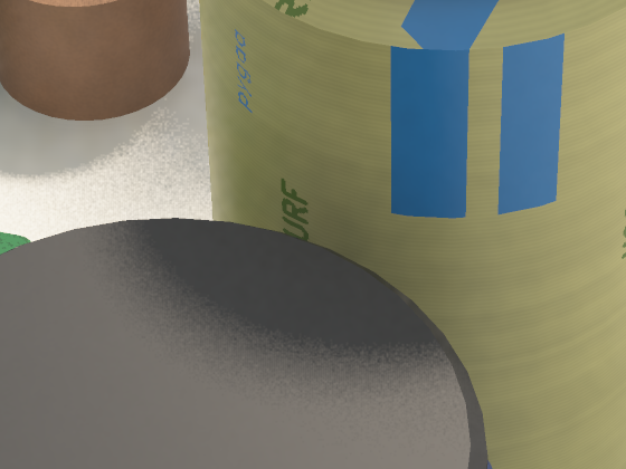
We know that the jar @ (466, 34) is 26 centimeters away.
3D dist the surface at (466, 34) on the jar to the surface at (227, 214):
4 centimeters.
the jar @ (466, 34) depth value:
26 centimeters.
